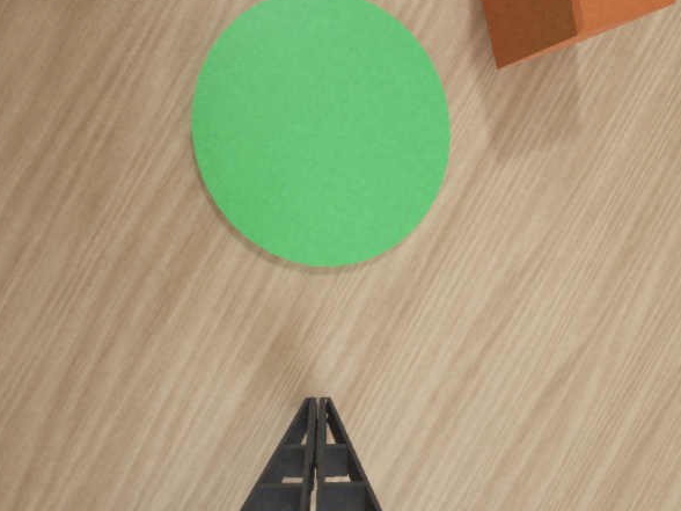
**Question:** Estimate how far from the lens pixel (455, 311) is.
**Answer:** 7.1in

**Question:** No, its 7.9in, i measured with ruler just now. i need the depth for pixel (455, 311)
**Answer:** 7.9in

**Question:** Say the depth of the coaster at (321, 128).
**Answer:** 6.6in

